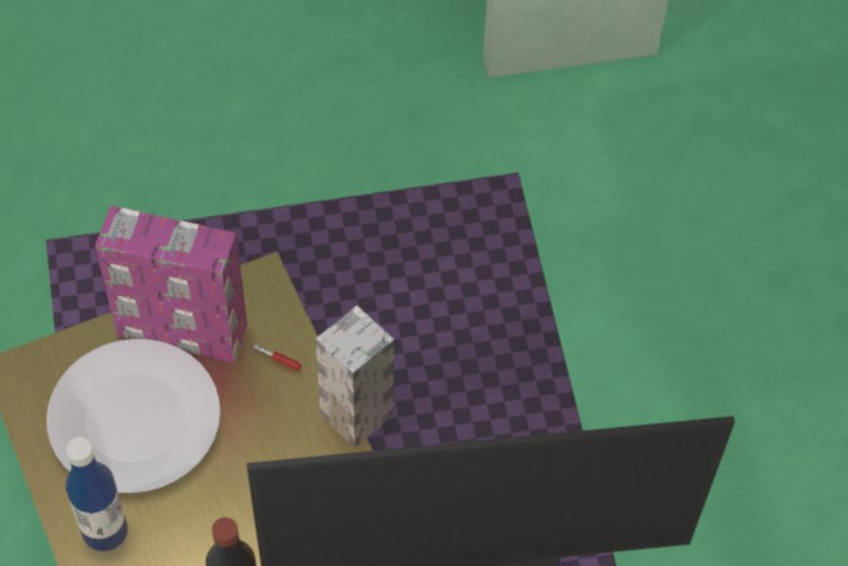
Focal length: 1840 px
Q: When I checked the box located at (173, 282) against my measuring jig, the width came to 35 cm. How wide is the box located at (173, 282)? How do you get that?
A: Real size = 35.0 cm (as stated)
There's nothing to calculate: the width is 35.0 cm.
